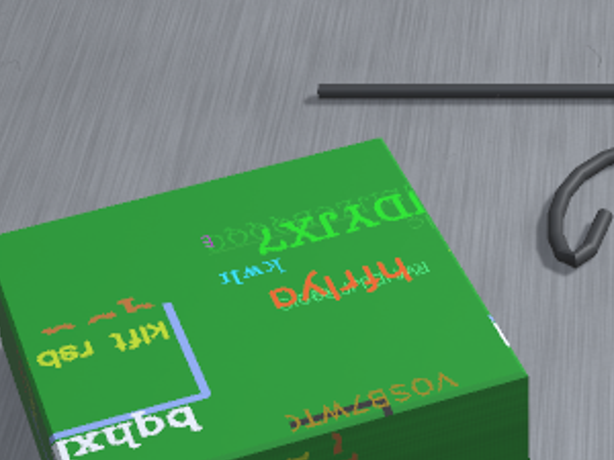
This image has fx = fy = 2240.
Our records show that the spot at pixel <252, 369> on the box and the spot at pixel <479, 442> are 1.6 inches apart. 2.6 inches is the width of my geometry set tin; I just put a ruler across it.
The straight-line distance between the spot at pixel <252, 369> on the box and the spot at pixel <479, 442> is 1.6 inches.
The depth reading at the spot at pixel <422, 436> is 14.8 inches.
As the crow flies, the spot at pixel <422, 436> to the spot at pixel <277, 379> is 1 inch.
